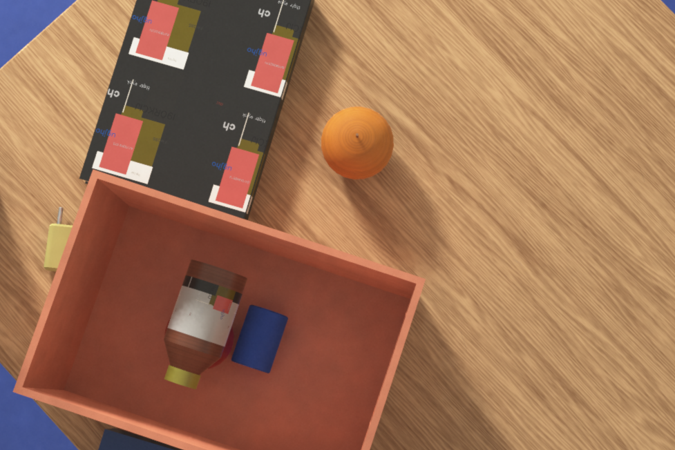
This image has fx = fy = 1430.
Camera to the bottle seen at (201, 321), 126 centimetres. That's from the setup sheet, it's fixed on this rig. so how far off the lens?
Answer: Depth: 126 centimetres.
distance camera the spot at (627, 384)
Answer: The camera is 137 centimetres from the spot at (627, 384).
